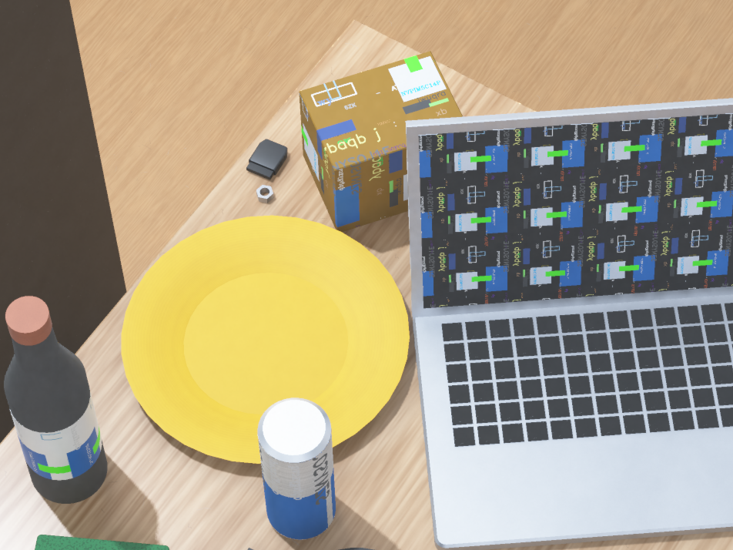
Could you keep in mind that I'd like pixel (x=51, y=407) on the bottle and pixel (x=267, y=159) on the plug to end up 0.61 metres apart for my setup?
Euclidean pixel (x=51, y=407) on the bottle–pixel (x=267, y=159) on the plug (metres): 0.37
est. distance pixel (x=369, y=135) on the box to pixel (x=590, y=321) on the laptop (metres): 0.23
